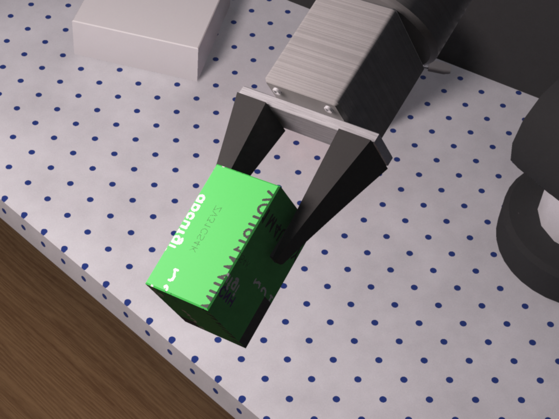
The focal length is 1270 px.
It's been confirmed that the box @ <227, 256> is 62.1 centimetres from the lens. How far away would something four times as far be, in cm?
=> 248.4 centimetres
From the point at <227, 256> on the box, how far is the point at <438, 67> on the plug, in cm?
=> 56.7 centimetres
